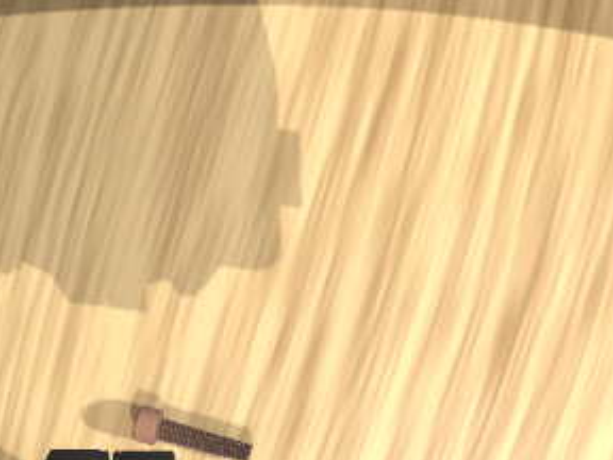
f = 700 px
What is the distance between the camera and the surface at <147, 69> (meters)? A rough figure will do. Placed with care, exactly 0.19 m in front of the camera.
0.19 m

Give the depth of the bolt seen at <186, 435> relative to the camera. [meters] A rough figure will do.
0.18 m

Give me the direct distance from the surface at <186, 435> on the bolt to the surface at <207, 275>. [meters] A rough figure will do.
0.04 m

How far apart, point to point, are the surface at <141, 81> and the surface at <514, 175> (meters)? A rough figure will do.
0.11 m

